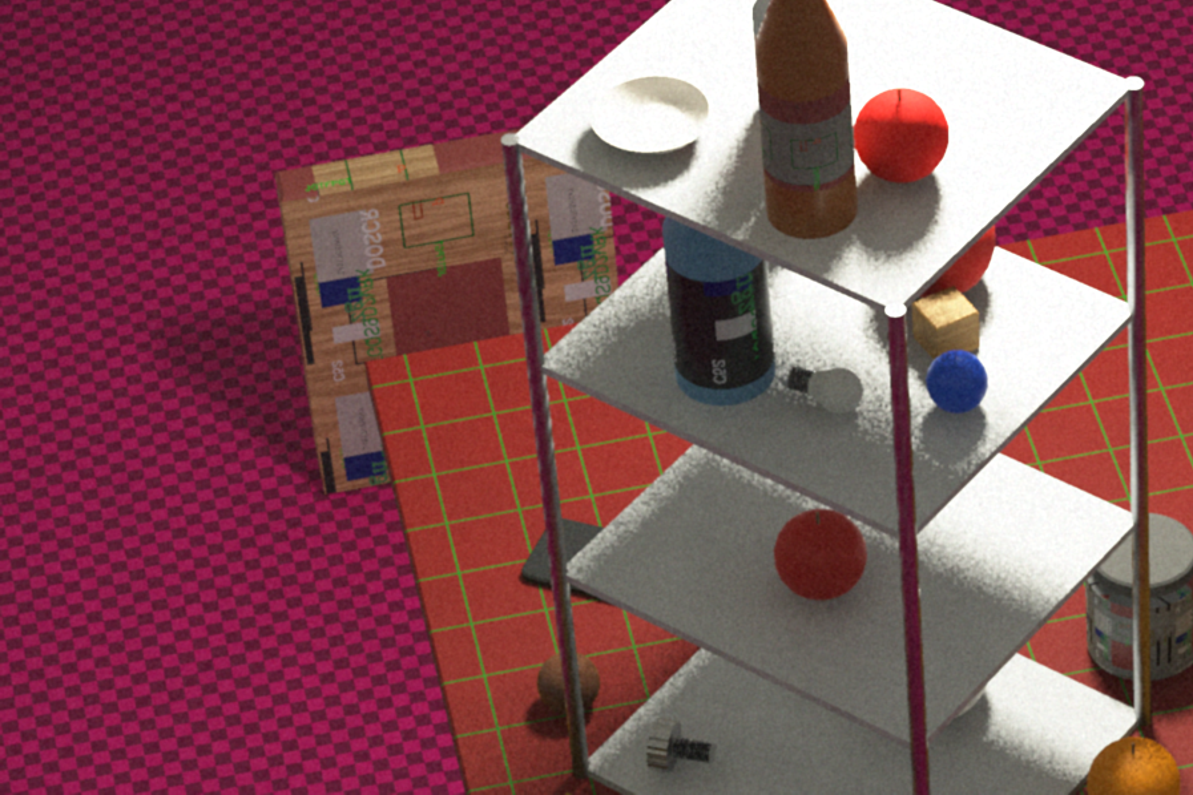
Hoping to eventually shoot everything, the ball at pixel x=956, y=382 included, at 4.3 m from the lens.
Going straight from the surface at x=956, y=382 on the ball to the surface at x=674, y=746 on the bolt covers 0.47 m.
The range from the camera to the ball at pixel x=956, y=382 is 3.63 m.
